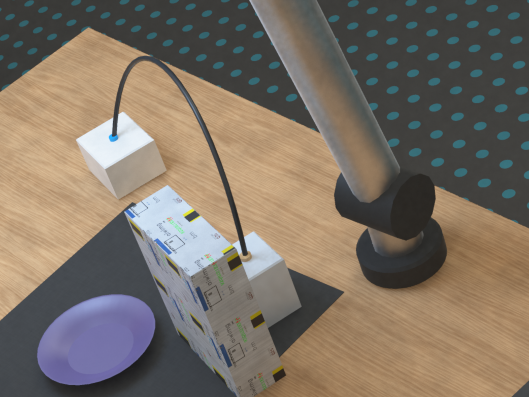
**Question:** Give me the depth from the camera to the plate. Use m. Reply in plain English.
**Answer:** 2.19 m.

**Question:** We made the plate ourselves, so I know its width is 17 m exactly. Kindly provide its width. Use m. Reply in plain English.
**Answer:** It looks closer to 0.16 m, so I'd double-check that 17 m.

